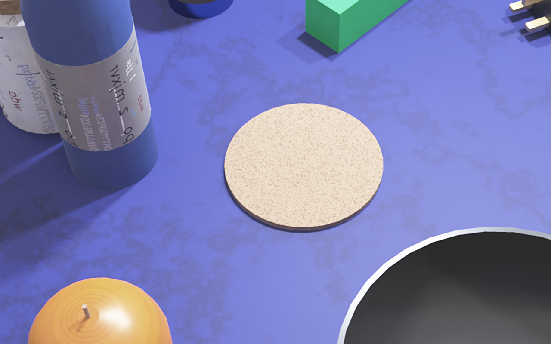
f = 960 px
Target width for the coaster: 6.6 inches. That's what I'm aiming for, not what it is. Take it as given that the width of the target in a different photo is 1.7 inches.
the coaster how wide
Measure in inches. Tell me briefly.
Something like 4.1 inches.
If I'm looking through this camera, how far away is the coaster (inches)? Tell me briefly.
The coaster sits about 24.7 inches away.
